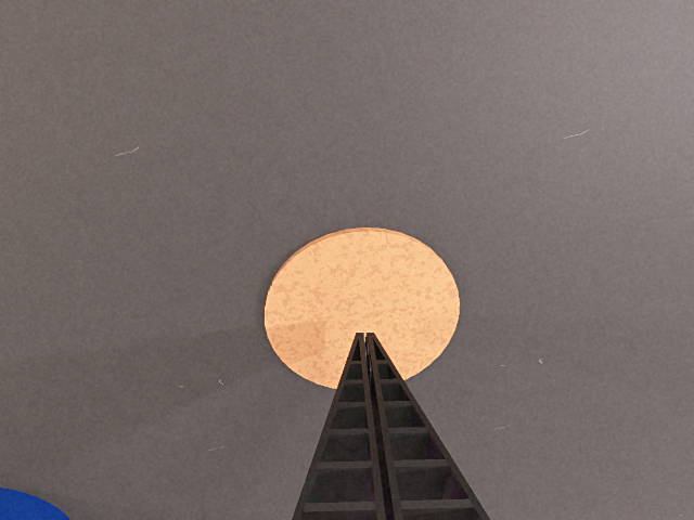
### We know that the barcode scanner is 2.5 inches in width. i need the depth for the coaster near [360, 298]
Around 6.7 inches

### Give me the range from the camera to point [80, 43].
Around 4.8 inches

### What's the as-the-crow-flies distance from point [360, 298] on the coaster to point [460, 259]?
Around 1.9 inches

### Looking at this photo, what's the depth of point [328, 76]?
Around 5.1 inches

